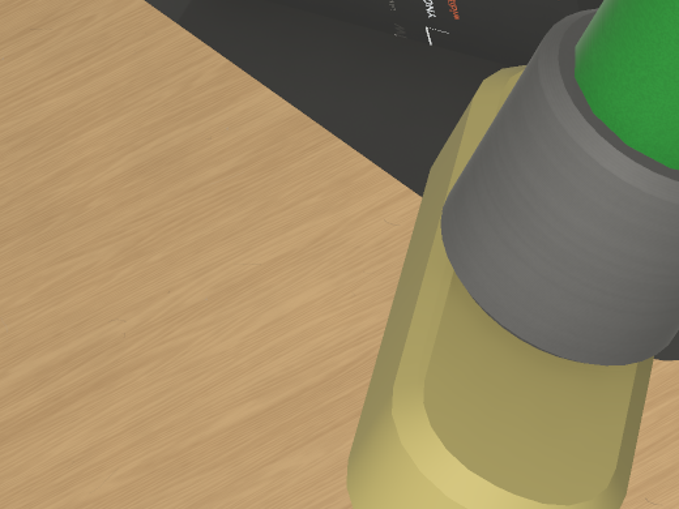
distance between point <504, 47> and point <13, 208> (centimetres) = 120
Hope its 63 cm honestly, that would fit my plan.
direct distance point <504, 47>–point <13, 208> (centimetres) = 120
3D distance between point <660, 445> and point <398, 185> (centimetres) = 29
